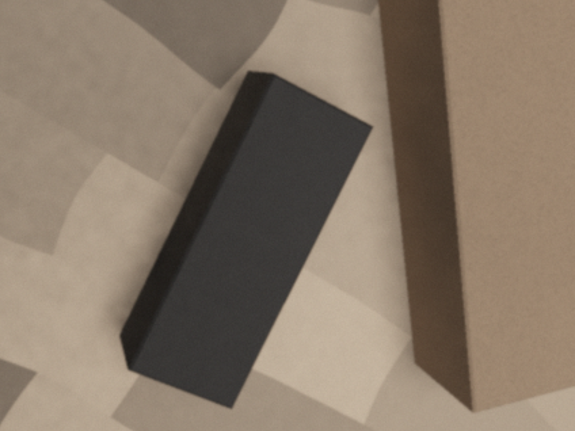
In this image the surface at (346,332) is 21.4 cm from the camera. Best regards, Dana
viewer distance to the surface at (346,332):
21.4 cm
